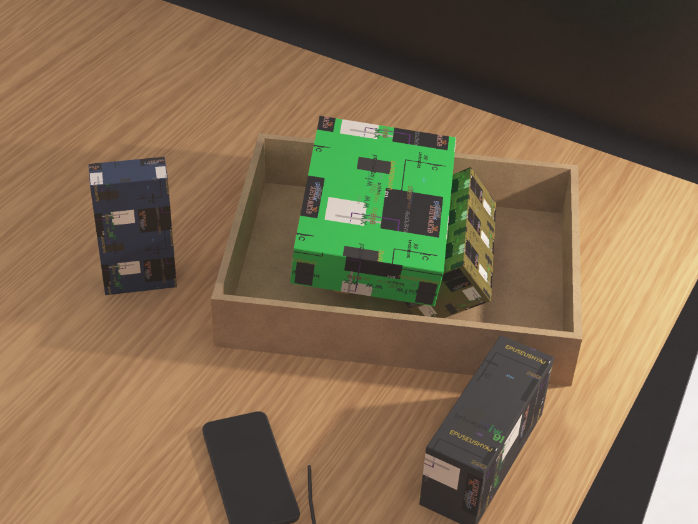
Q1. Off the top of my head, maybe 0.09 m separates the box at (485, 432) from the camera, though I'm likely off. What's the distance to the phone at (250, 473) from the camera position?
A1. Around 1.26 m.

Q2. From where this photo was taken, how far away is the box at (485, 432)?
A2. Around 1.2 m.

